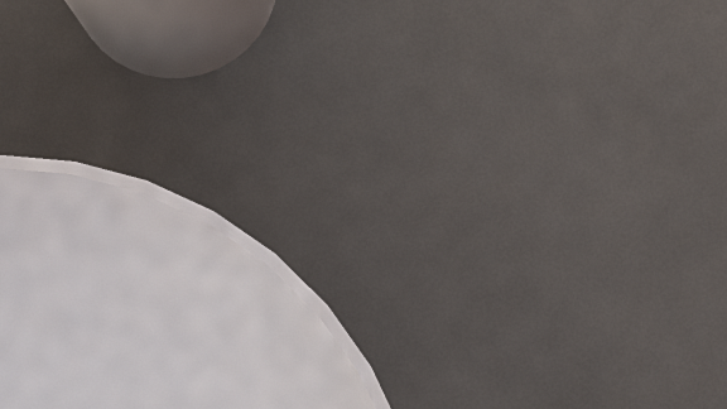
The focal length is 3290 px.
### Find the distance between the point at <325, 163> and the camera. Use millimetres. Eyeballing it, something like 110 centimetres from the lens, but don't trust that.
807 mm

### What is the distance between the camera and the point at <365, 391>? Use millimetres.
721 mm

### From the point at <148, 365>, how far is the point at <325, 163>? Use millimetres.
70 mm

